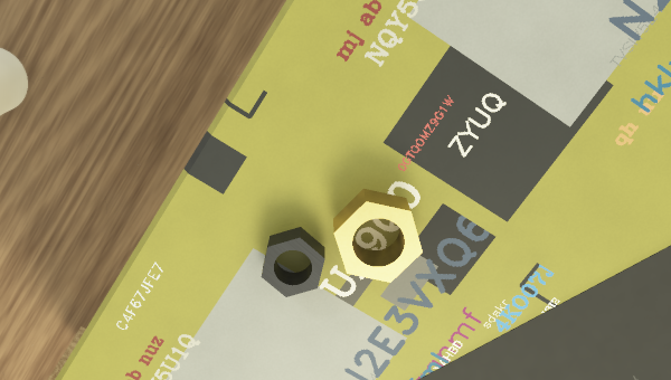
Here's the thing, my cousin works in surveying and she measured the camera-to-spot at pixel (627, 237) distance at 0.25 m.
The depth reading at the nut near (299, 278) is 0.245 m.
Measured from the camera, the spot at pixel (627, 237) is 0.25 m away.
